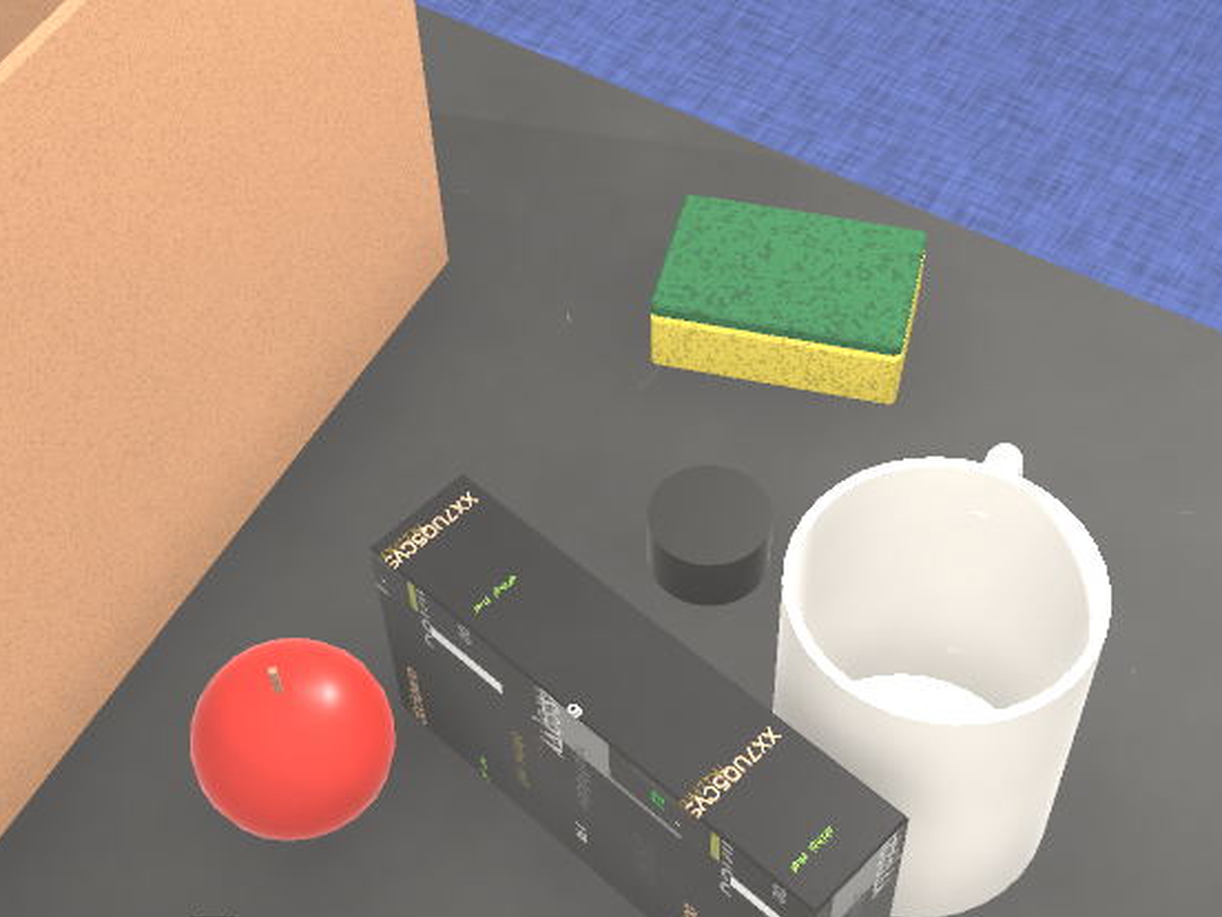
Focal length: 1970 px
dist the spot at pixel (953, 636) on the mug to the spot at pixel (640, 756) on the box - 13 cm
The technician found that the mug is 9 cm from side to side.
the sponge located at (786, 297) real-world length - 9 cm
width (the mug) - 9 cm
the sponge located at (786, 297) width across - 6 cm
